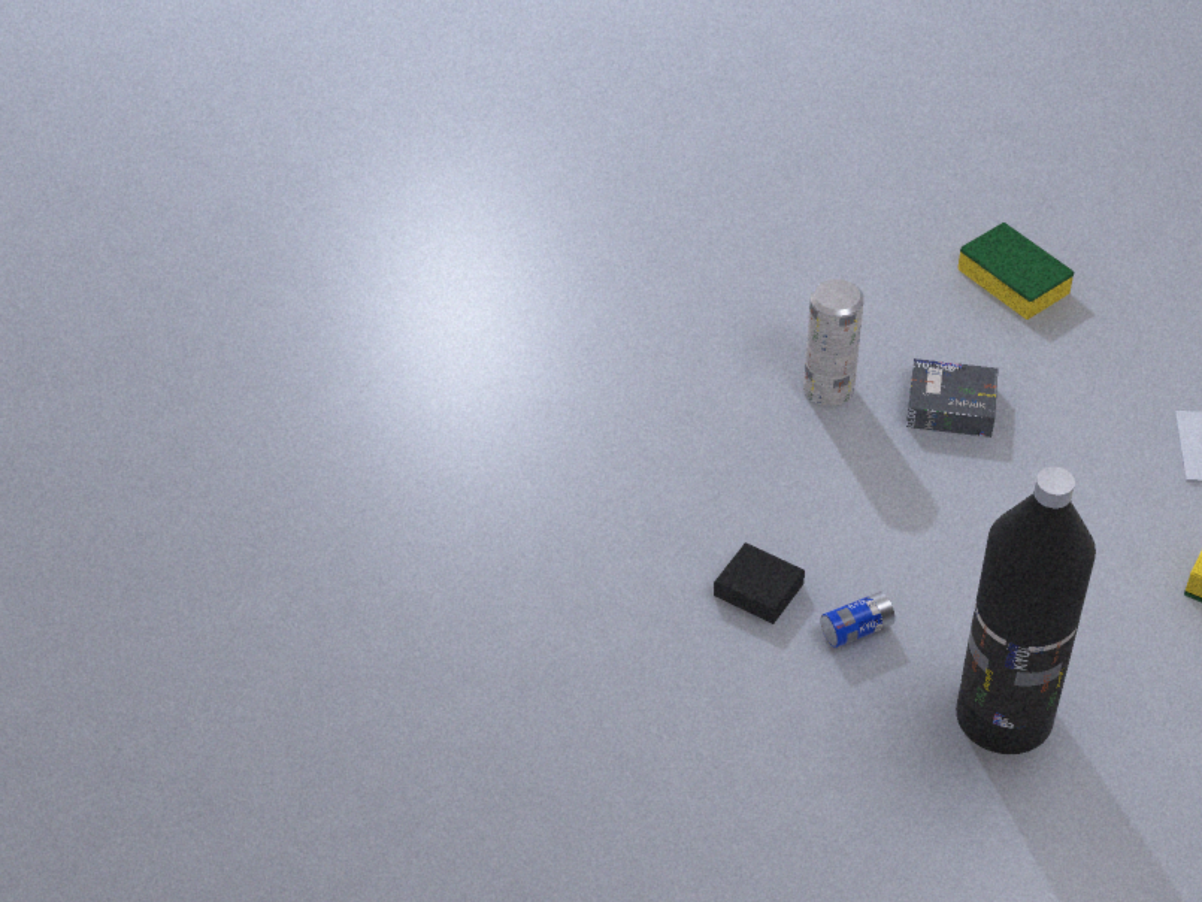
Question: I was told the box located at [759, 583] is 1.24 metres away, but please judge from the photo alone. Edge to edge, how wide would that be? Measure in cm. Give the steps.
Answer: Depth ~ 189.3 cm
Edge pixels: (726, 567), (792, 598)
Size in pixels = sqrt((792 - 726)**2 + (598 - 567)**2) = 73 px
Focal length ~ 2030 px
Physical size = depth * size in pixels / focal length = 189.3 * 73 / 2030 = 6.8 cm
